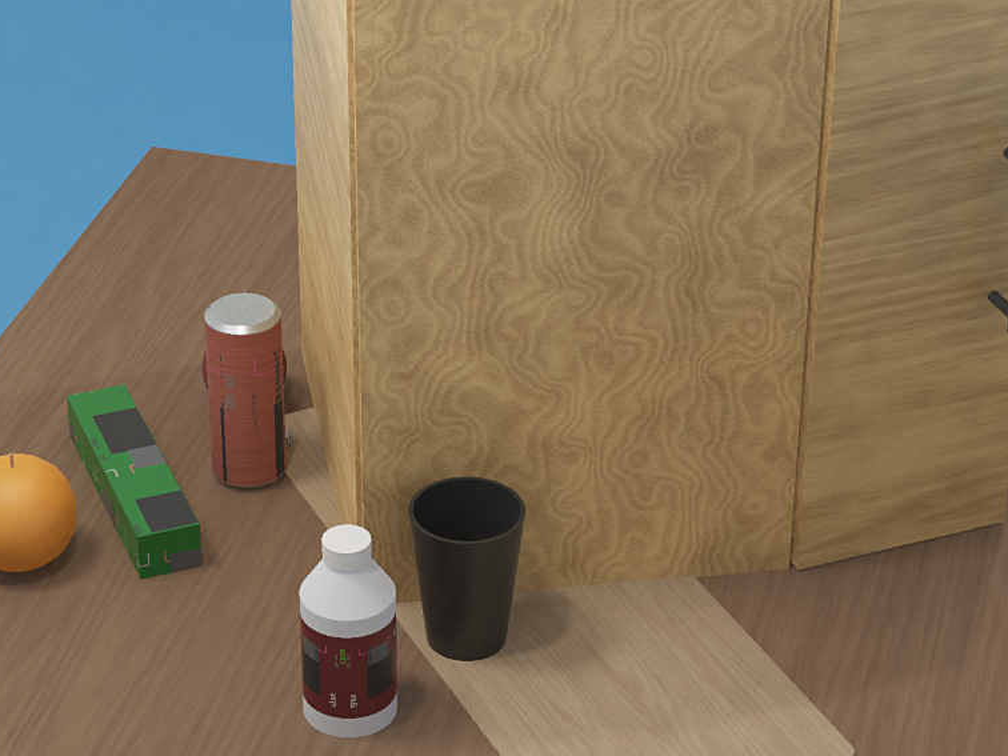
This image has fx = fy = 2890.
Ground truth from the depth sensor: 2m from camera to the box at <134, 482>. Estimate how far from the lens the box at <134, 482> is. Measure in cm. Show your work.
Depth = 200.0 cm (your figure)
No estimate is needed, so the answer is 200.0 cm.
